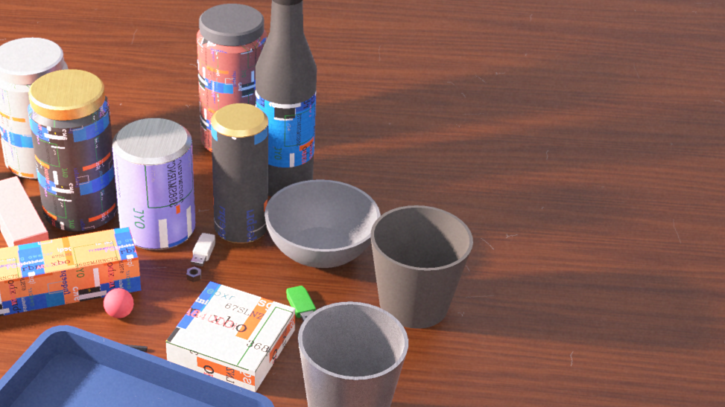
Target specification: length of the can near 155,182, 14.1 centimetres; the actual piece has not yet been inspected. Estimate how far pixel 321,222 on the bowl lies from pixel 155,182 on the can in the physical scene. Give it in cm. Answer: approximately 17.9 centimetres
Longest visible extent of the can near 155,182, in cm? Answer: approximately 12.6 centimetres
